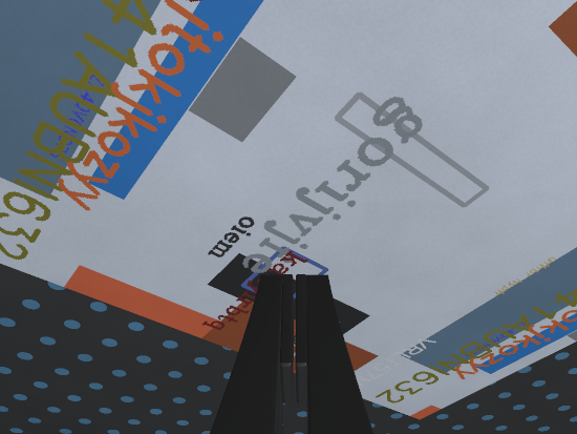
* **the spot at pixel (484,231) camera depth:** 15.5 cm.
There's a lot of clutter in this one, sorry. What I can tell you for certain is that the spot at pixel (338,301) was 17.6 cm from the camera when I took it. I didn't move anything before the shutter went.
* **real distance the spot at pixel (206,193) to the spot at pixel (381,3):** 6.7 cm.
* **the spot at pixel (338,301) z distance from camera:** 17.6 cm.
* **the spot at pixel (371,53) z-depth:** 11.4 cm.
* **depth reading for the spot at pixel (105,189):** 14.1 cm.
